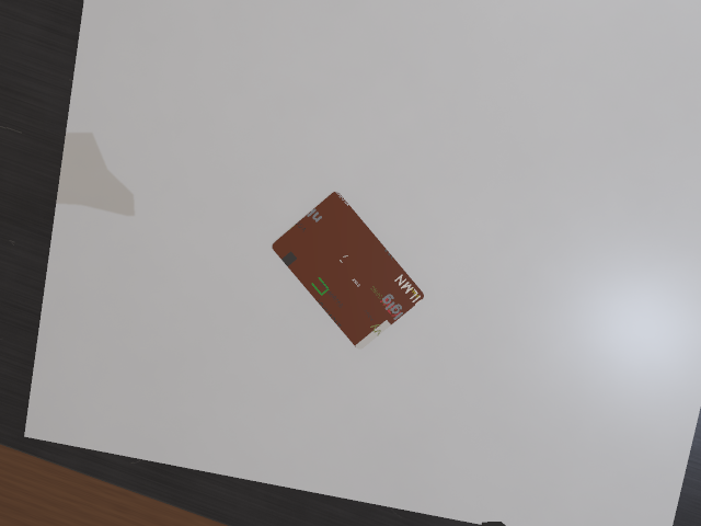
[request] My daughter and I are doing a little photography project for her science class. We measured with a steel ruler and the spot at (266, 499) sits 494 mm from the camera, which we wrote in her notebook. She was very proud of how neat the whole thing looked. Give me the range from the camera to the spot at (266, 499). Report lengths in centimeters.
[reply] 49.4 centimeters
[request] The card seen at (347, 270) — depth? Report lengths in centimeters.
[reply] ~47.4 centimeters
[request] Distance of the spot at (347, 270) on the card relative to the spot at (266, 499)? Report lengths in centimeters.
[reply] ~17.6 centimeters
